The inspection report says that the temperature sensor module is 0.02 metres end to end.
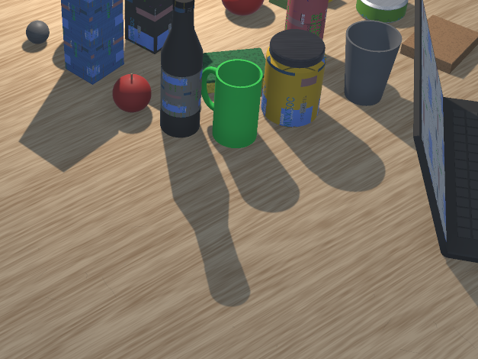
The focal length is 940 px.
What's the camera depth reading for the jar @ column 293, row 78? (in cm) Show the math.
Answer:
Physical size ≈ 14.6 cm
Endpoints: (286, 126), (300, 29)
Size in pixels = √((300 − 286)² + (126 − 29)²) = 98 px
Distance = focal length × physical size / size in pixels = 940 × 14.6 / 98 = 140.0 cm
